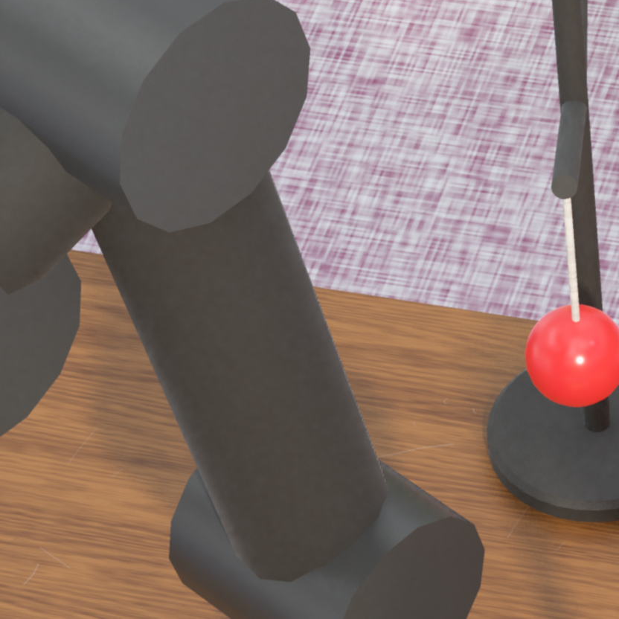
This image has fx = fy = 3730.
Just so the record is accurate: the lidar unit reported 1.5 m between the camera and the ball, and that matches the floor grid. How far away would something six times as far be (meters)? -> 9 meters
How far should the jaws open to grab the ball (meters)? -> 0.04 meters
